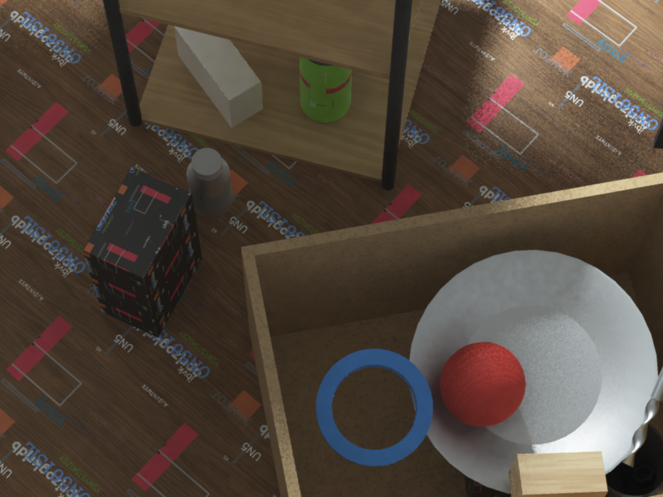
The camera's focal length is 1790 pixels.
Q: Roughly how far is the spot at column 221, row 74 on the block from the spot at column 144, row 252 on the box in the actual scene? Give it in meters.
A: 0.26 m
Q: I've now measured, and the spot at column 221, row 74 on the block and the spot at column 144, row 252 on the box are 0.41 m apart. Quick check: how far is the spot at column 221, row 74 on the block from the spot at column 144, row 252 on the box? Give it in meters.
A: 0.41 m
